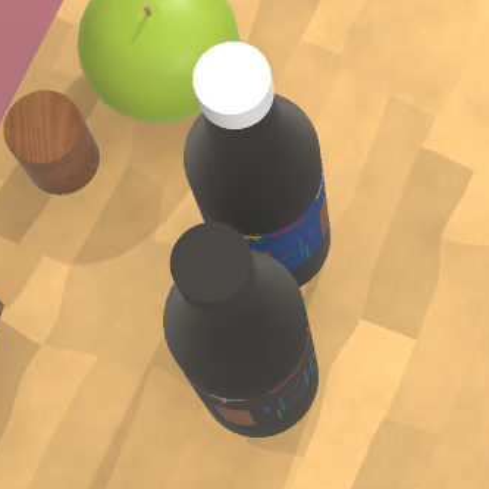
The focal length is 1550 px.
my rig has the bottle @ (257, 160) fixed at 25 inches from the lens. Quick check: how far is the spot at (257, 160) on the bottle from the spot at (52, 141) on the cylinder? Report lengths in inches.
6.8 inches
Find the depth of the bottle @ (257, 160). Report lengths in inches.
No need to estimate: it's 25 inches.
